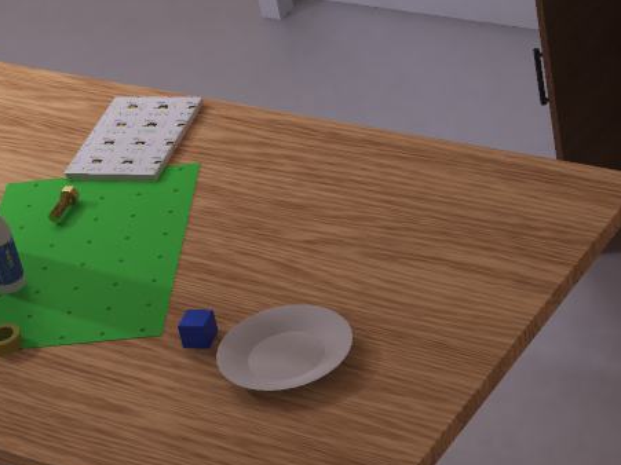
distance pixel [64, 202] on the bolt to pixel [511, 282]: 0.73 m.
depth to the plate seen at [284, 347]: 2.78 m.
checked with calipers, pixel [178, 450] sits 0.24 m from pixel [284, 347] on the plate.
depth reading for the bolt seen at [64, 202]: 3.39 m.
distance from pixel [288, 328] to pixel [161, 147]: 0.58 m.
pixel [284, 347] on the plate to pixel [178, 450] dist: 0.24 m.
